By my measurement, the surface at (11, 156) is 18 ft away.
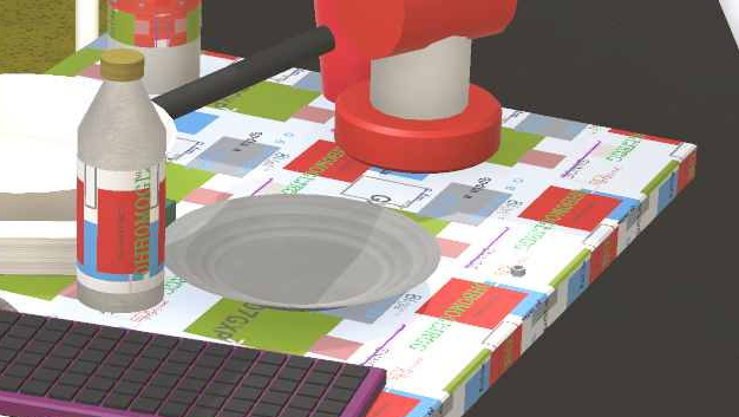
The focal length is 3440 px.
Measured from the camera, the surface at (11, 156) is 18 ft away.
